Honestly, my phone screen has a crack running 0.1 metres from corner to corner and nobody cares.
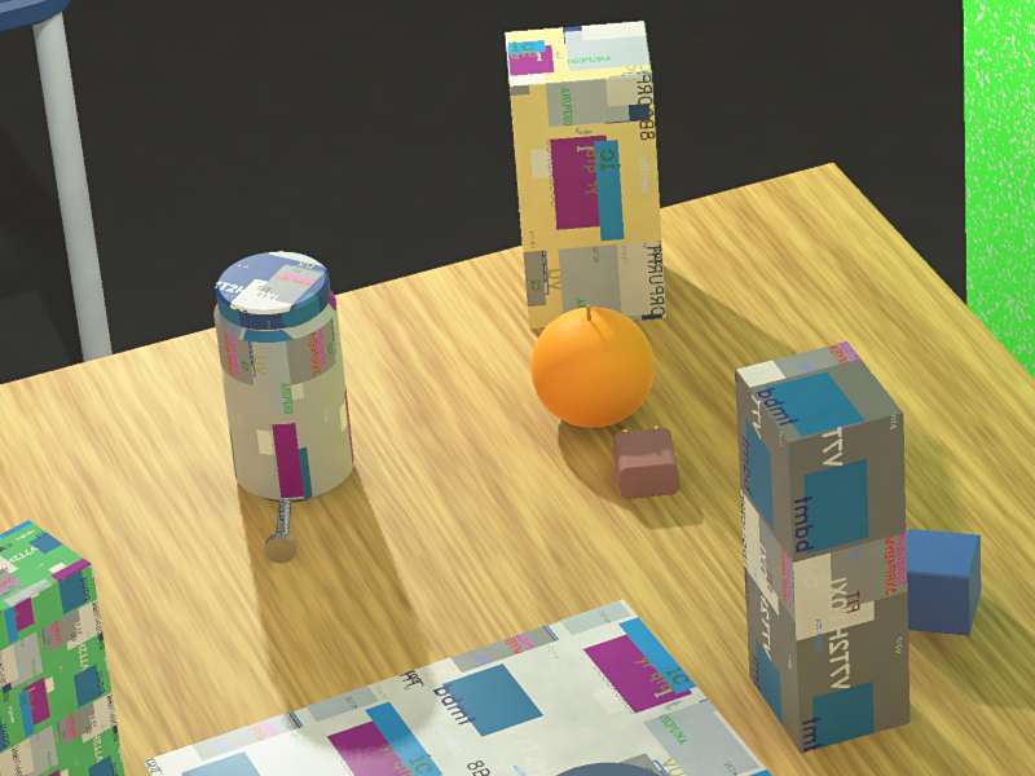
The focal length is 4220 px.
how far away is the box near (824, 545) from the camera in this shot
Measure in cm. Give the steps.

Physical size ≈ 22.1 cm
Opposite edges: (816, 349), (836, 742)
Size in the image = √((836 − 816)² + (742 − 349)²) = 394 px
Depth = focal length × physical size ÷ size in the image = 4220 × 22.1 ÷ 394 = 236.7 cm
